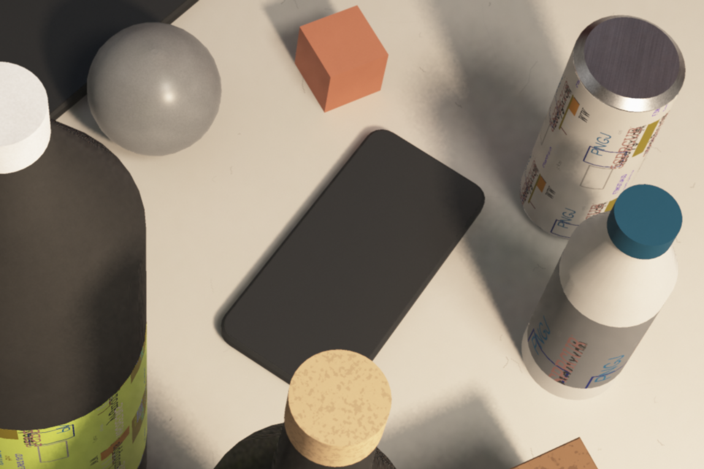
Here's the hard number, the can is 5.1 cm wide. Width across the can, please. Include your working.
Actual size = 5.1 cm, as given
Answer: 5.1 cm
